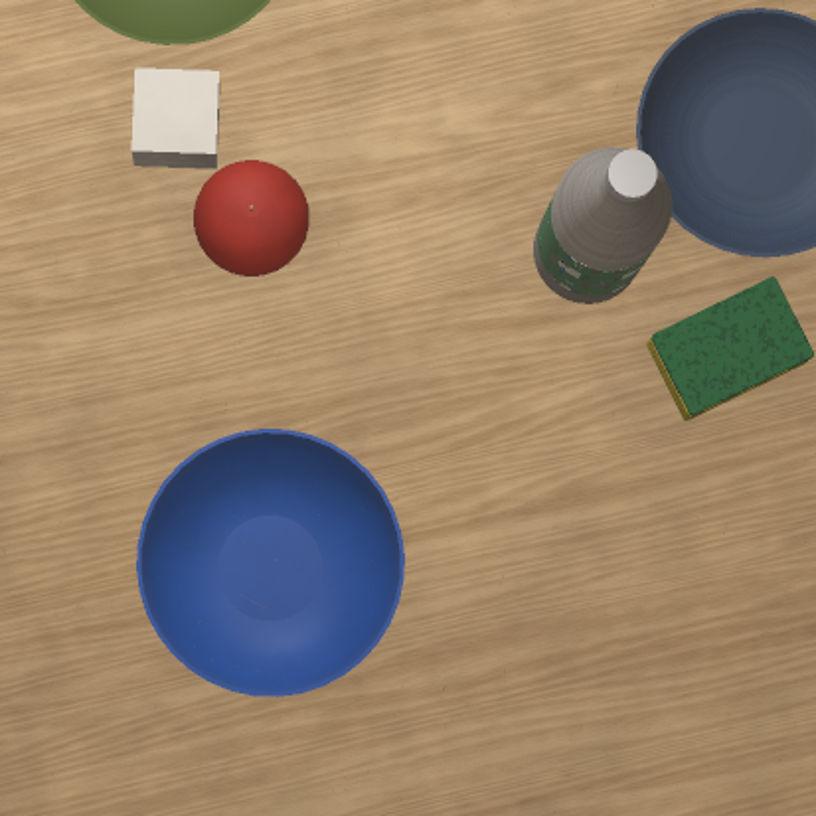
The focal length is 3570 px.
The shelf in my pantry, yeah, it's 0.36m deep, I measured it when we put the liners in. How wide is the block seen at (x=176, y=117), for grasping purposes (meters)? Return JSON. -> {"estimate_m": 0.06}
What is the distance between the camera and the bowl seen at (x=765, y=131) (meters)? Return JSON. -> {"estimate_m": 2.51}
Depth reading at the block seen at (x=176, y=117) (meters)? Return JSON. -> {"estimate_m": 2.45}
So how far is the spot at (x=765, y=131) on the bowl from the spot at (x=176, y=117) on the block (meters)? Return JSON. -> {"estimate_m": 0.42}
